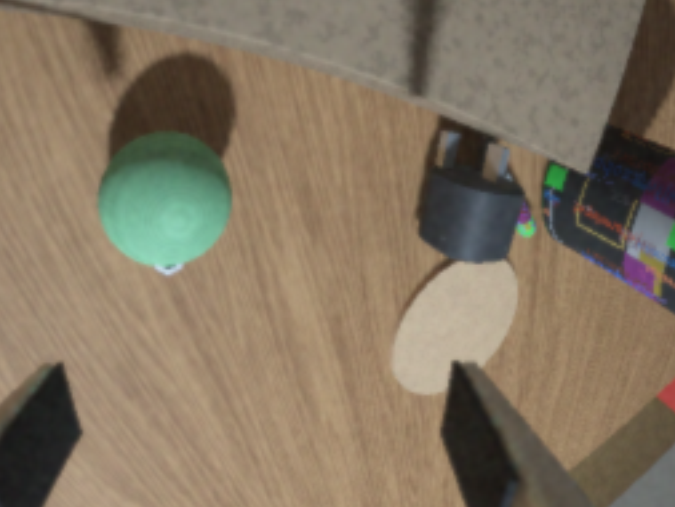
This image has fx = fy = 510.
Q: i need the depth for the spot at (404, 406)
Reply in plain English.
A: Looks like 27.4 centimetres.
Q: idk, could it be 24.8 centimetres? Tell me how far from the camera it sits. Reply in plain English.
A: 27.4 centimetres, roughly.
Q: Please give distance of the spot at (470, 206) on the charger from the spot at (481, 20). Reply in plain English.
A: Looks like 7.5 centimetres.
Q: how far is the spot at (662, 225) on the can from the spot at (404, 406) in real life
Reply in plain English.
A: Straight line: 16.8 centimetres.
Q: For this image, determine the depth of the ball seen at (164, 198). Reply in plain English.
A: 12.4 centimetres.
